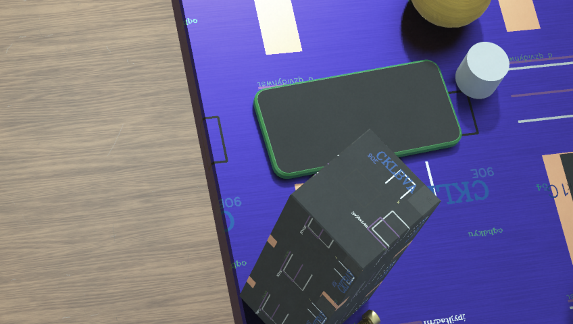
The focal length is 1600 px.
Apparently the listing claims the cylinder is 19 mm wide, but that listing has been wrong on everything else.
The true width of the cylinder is 32 mm.
